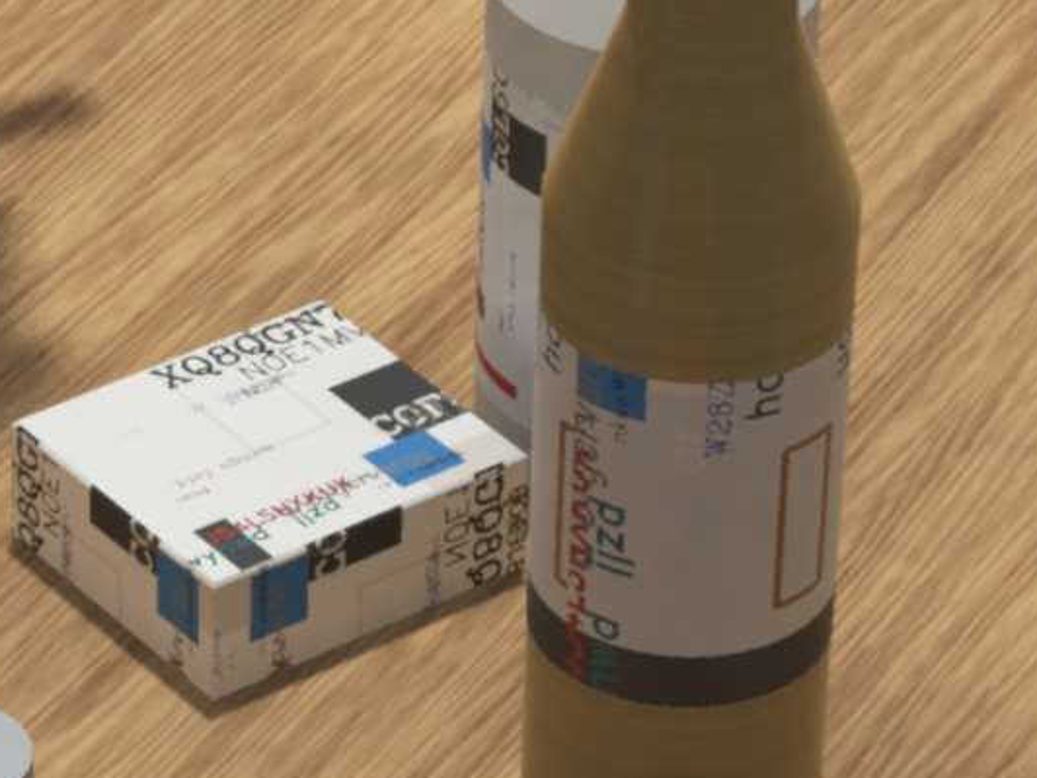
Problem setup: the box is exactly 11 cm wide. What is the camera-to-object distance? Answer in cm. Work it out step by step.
Real size: about 11.0 cm (as stated)
Opposite edges: (69, 580), (464, 409)
Size in the image = sqrt((464 - 69)^2 + (580 - 409)^2) = 430 px
Focal length: about 6480 px
Depth = focal length * real size / size in the image = 6480 * 11.0 / 430 = 165.8 cm
